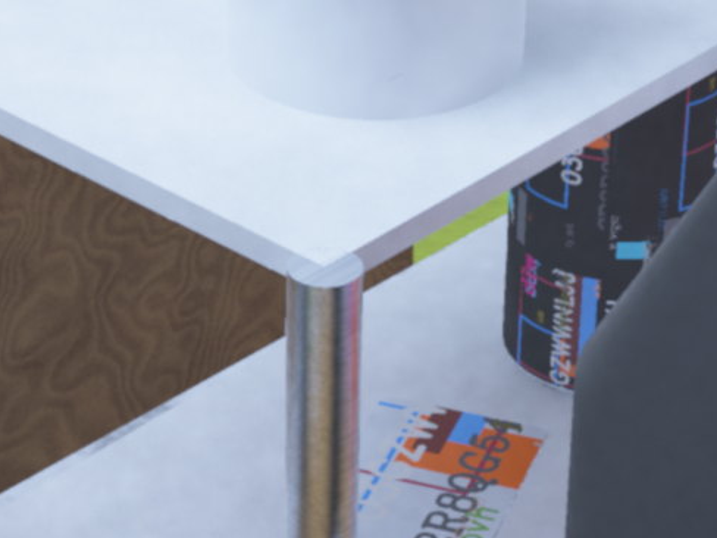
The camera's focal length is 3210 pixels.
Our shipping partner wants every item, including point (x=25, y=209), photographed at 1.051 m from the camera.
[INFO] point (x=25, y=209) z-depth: 1.236 m
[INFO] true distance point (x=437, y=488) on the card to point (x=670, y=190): 0.113 m
